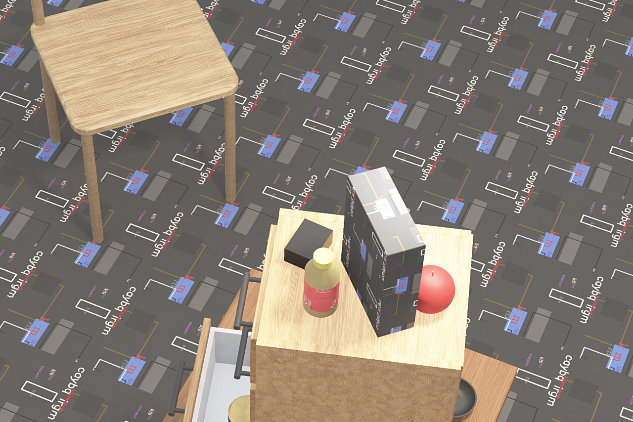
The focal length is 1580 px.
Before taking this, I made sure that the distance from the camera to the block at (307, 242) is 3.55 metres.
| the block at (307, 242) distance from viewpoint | 3.55 metres |
